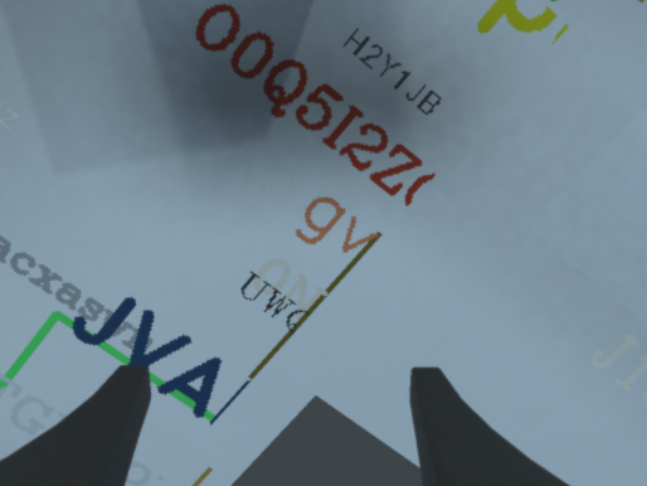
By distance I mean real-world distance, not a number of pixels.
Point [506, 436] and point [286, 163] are 3.7 inches apart.
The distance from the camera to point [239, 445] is 8.3 inches.
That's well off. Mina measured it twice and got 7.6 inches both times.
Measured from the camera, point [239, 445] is 7.6 inches away.
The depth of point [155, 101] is 6.4 inches.
